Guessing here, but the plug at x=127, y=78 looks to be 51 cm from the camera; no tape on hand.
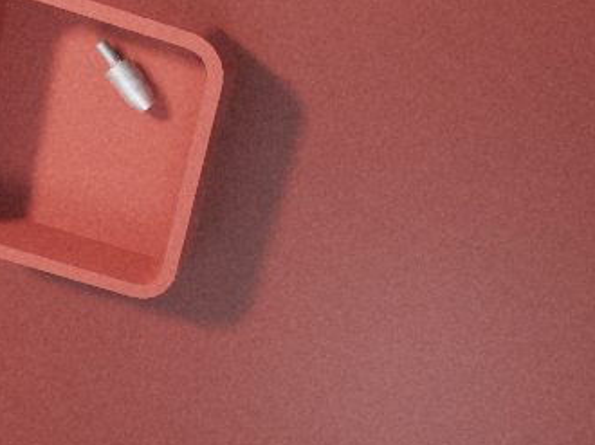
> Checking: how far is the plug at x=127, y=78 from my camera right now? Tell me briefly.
38 cm, roughly.
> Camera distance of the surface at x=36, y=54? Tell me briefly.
Roughly 39.3 cm from the viewpoint.
